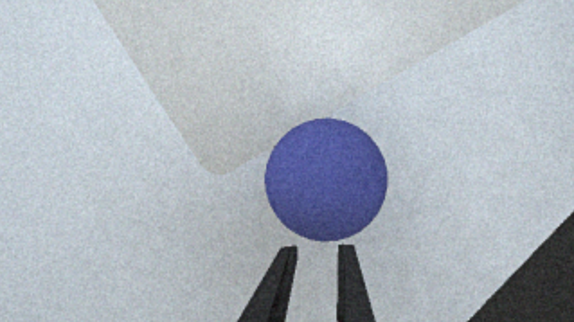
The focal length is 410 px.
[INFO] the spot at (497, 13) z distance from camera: 231 millimeters.
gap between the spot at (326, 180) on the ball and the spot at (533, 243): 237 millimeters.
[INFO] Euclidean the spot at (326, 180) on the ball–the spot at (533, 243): 237 millimeters.
